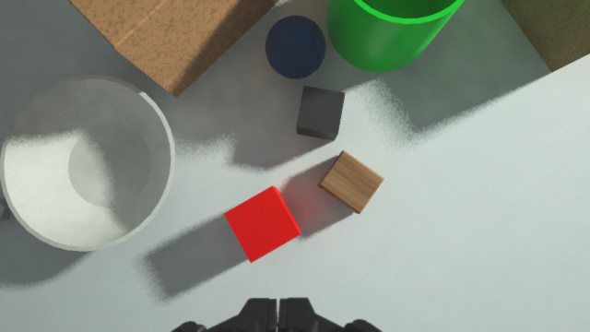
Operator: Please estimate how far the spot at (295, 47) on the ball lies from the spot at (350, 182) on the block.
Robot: Around 0.096 meters, point to point.
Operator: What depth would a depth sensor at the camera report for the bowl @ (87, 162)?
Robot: About 0.269 meters.
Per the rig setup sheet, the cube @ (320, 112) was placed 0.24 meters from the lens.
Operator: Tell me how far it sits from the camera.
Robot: That's 0.24 meters.
